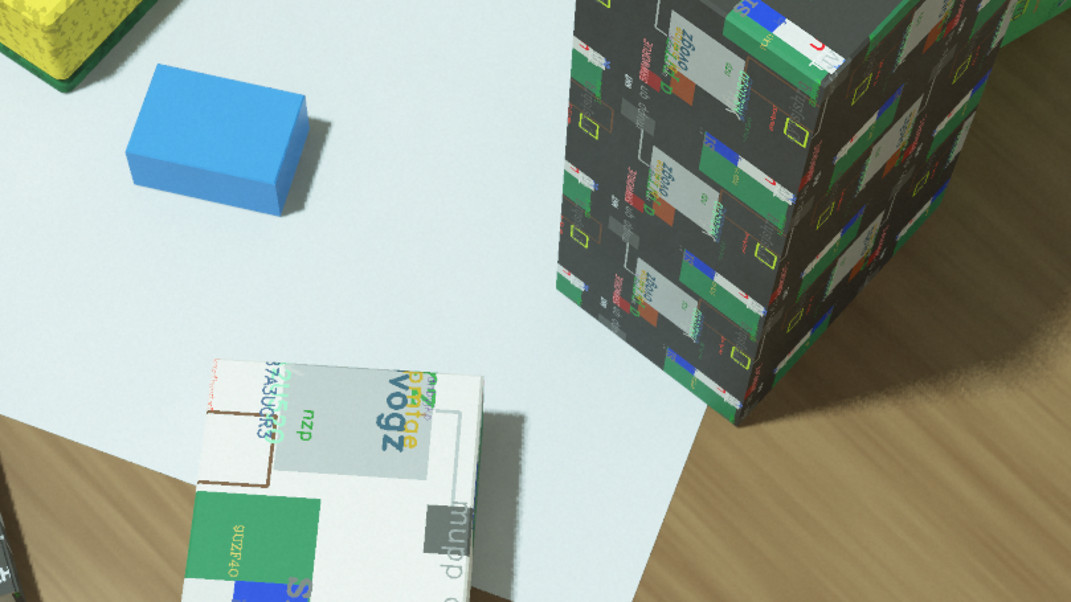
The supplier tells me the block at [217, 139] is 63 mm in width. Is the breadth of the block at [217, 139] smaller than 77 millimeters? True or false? true
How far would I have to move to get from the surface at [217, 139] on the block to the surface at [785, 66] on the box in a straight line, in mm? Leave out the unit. 288
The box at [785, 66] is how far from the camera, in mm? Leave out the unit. 616
